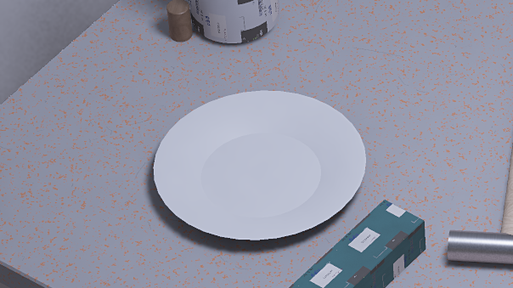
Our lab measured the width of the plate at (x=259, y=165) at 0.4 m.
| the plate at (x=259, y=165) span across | 0.4 m |
